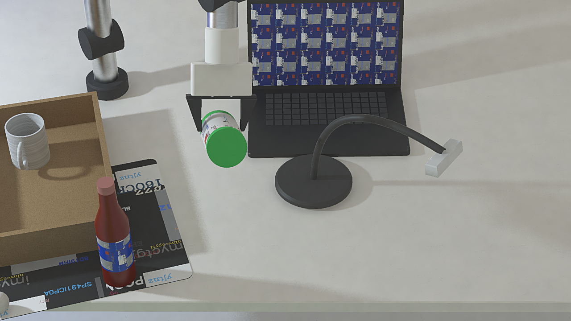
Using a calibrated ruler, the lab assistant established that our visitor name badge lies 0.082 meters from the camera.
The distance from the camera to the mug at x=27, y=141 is 2.18 meters.
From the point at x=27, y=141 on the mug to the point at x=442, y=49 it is 0.99 meters.
